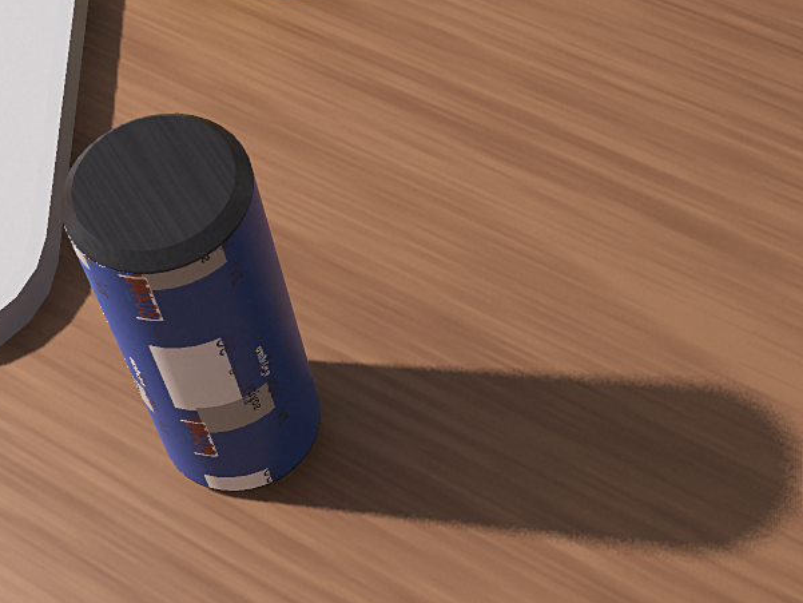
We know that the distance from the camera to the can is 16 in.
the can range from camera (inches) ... 16
